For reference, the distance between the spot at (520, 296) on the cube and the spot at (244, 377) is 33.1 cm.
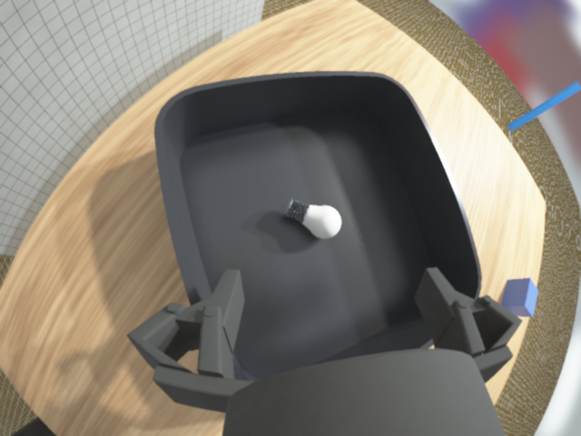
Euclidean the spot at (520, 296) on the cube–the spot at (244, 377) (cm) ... 33.1
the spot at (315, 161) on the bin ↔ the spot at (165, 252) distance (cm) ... 14
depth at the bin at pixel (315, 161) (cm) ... 20.1
